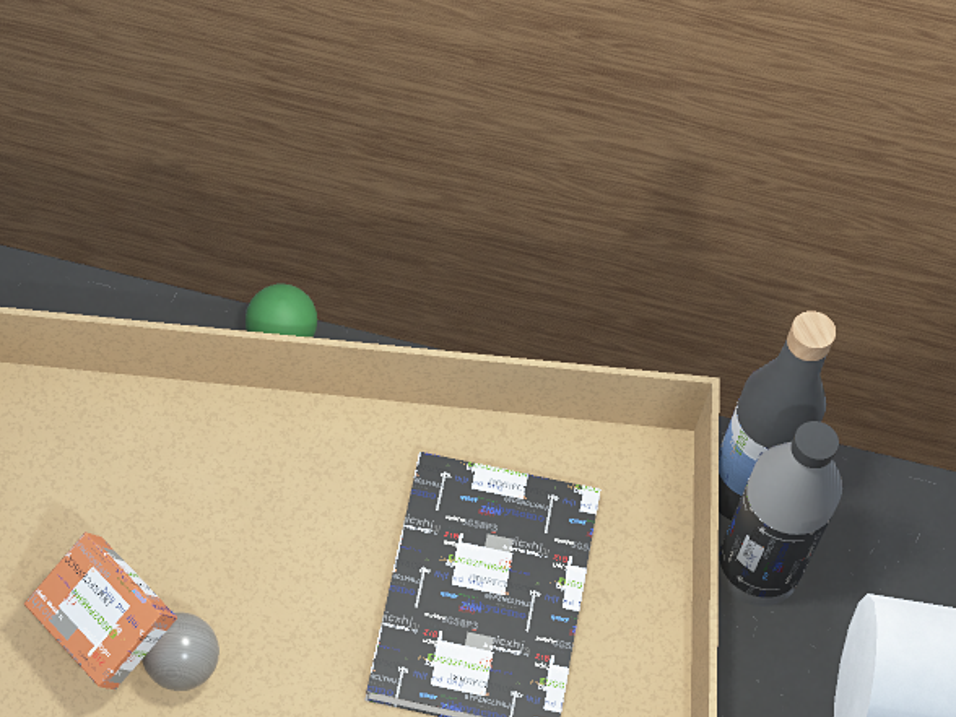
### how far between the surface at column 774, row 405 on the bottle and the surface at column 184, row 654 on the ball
0.45 meters

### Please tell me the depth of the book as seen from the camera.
1.75 meters

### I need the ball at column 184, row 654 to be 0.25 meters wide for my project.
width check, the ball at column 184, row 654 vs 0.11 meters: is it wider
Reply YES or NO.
NO

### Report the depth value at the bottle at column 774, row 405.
1.67 meters

